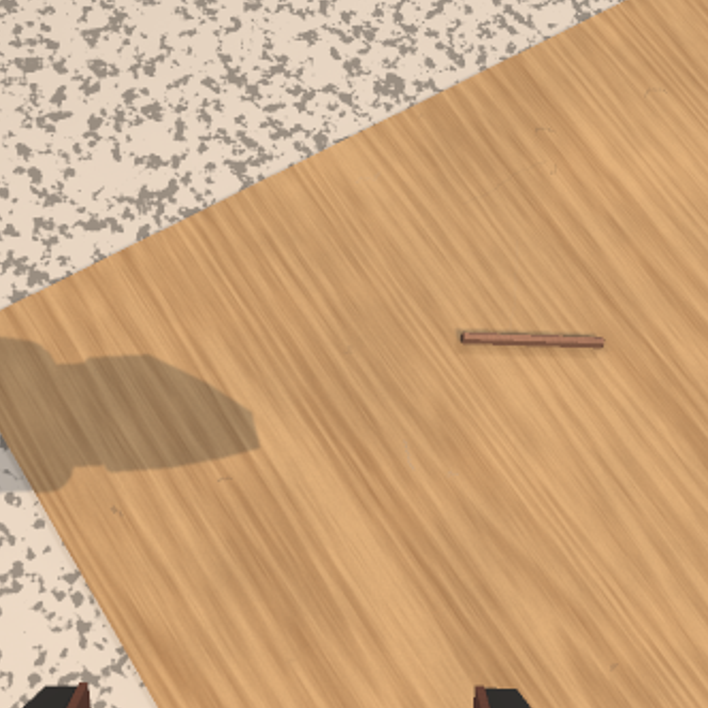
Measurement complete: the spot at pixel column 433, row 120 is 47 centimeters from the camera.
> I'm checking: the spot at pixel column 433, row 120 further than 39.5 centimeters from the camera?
yes
